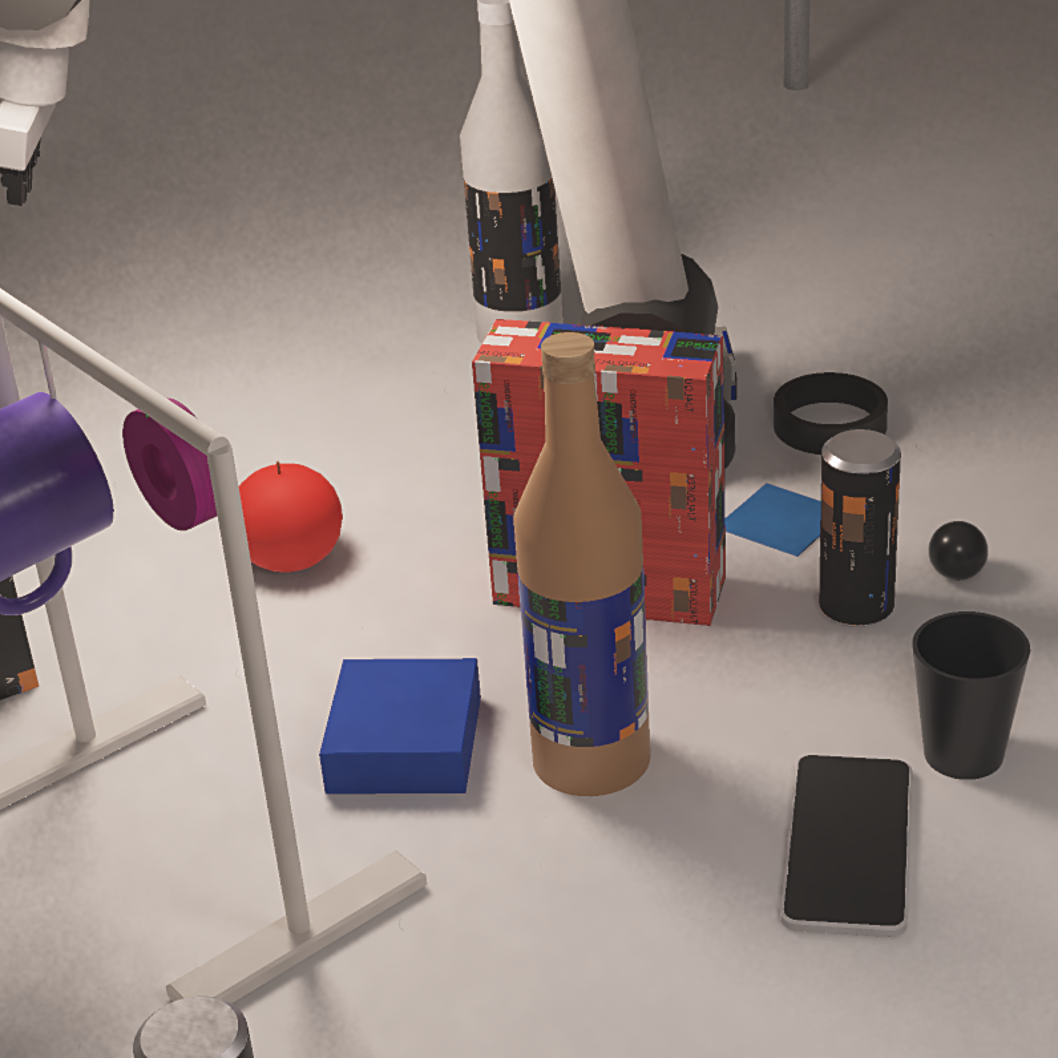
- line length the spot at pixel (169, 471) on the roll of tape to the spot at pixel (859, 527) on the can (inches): 19
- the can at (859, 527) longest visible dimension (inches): 6
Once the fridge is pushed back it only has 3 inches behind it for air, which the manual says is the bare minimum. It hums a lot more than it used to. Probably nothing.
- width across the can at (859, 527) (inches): 2
